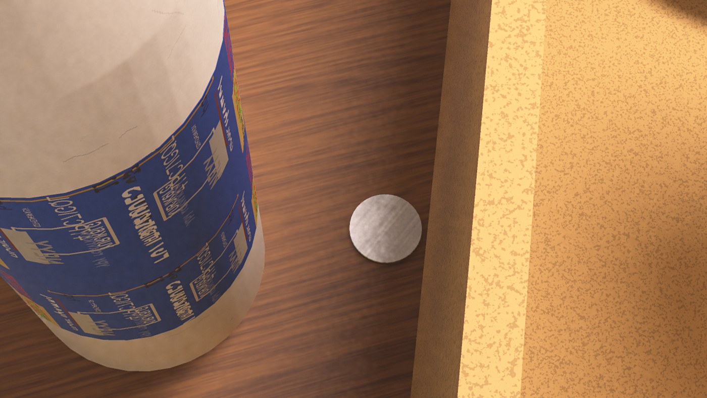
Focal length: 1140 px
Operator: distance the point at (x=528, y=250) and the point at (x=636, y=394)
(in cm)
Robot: 17.8
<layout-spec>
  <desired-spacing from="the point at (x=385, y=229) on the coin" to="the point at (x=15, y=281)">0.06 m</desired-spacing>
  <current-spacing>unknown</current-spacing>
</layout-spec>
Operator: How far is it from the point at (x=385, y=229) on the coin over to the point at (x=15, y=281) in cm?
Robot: 13
